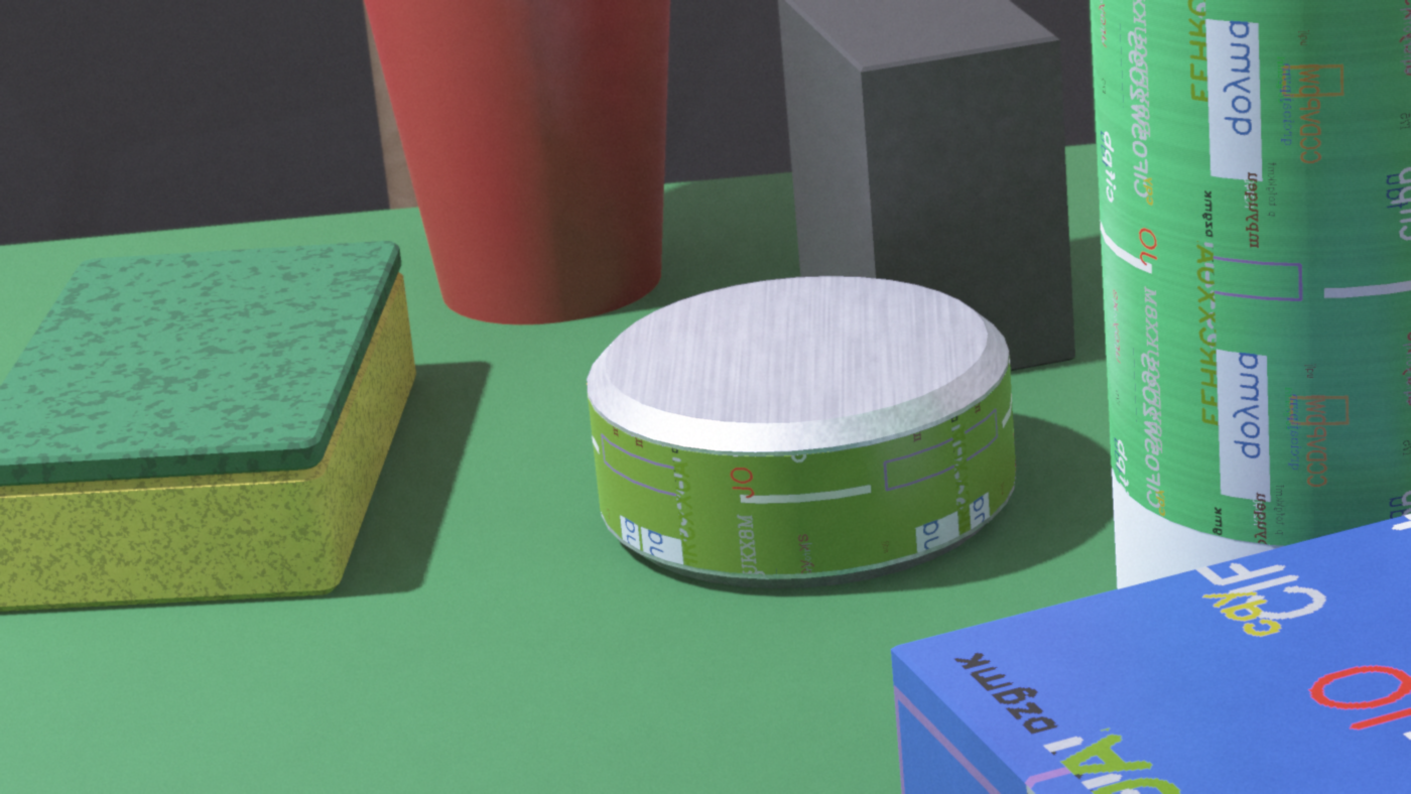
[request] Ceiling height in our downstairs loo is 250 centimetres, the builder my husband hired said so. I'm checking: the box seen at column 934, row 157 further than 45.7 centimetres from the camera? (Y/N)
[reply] Y
